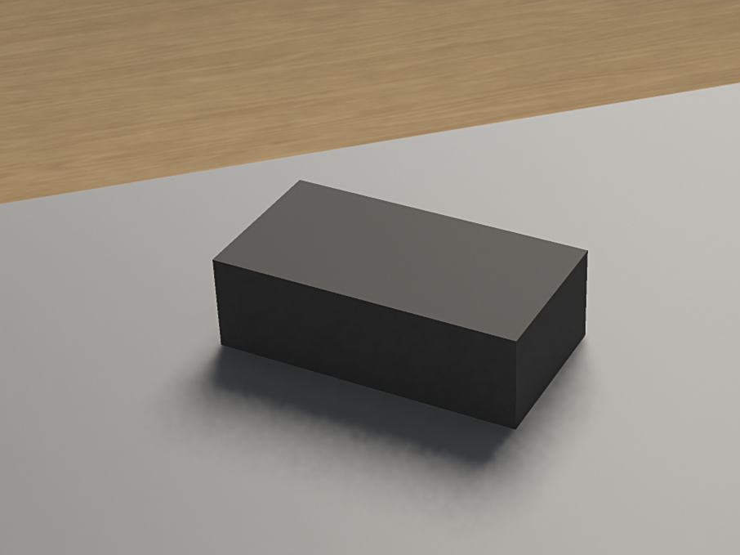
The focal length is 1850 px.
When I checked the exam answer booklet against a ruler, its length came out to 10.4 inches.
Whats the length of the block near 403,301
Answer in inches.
3.2 inches
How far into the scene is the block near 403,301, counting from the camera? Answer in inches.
15 inches
